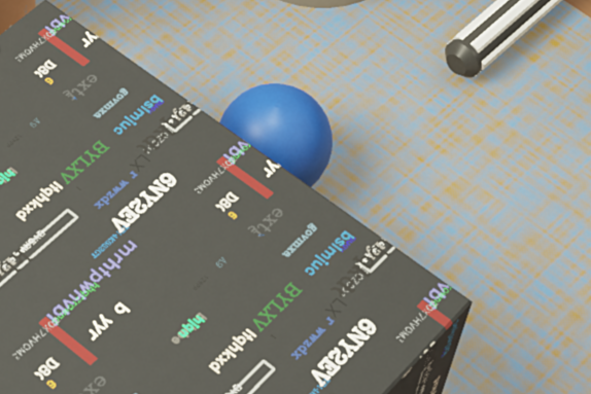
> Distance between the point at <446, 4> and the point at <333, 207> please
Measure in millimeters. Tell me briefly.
approx 153 mm
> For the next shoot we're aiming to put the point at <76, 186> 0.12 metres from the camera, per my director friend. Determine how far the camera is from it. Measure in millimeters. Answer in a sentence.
It's roughly 406 mm from the lens.
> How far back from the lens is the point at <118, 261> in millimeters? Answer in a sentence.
It's 393 mm away.
